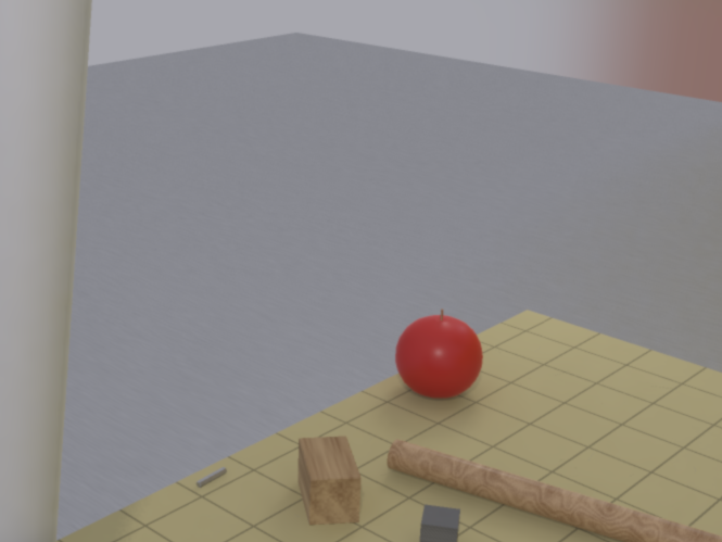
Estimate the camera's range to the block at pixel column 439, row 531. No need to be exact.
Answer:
32 inches
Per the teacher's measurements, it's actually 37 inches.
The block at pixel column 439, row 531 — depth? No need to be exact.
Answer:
37 inches
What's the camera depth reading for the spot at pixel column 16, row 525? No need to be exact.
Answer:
25 inches
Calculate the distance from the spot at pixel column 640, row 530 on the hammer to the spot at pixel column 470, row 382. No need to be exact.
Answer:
11 inches
